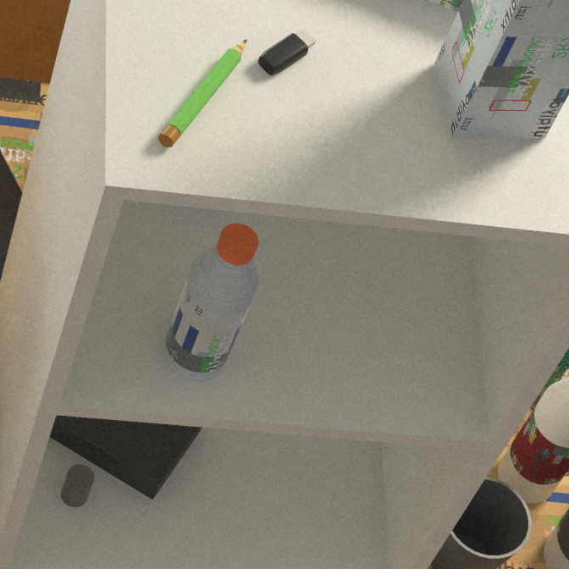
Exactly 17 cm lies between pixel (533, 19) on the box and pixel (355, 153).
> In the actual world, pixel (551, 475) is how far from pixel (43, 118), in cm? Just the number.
61
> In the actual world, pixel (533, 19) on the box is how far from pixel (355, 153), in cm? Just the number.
17
